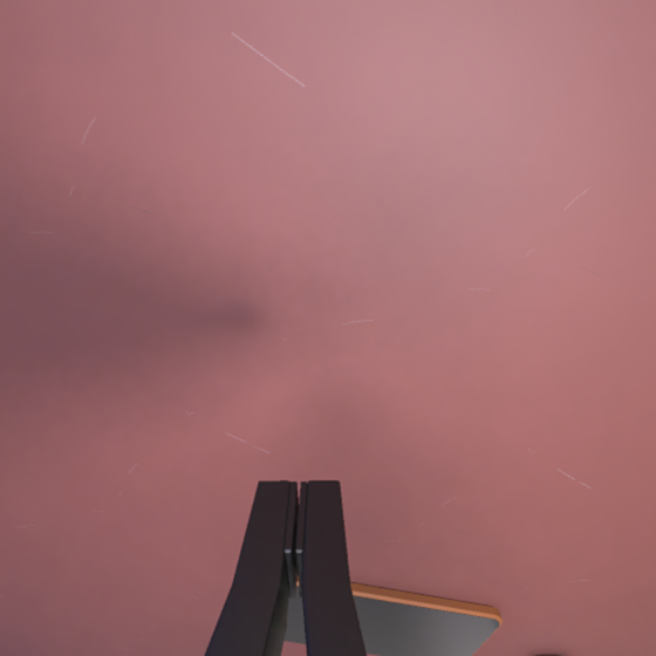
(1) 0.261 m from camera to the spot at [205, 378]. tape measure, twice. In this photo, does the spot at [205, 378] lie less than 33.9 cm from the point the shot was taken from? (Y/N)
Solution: Y
